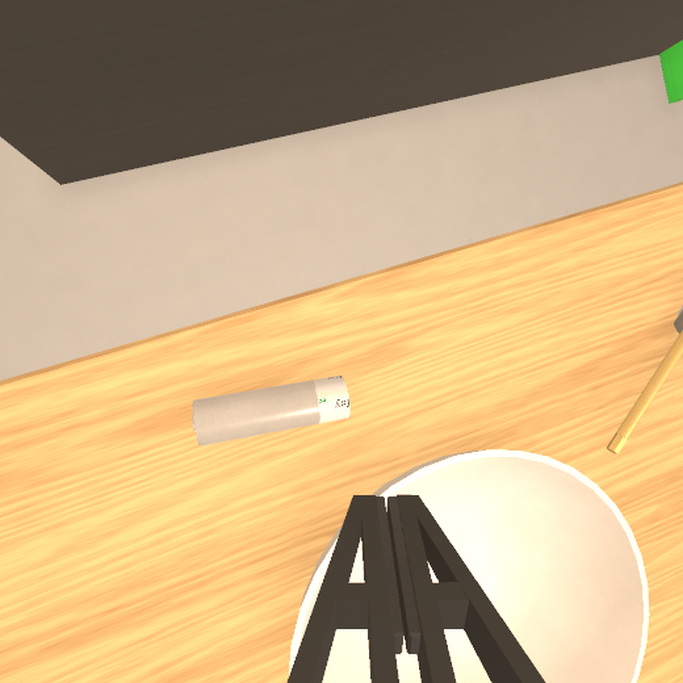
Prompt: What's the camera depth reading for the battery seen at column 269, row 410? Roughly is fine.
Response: Roughly 8 in.

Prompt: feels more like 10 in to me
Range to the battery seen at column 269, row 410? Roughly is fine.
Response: Roughly 8 in.

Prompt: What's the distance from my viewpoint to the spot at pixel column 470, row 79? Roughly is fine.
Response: Roughly 38 in.

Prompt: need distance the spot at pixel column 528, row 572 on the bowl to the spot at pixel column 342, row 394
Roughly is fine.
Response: Roughly 6 in.

